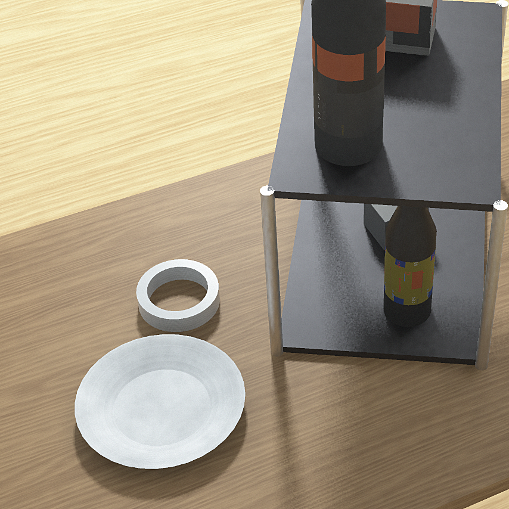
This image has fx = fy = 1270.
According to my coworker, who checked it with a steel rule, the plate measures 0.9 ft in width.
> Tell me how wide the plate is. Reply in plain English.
I'll go with the given 0.9 ft.
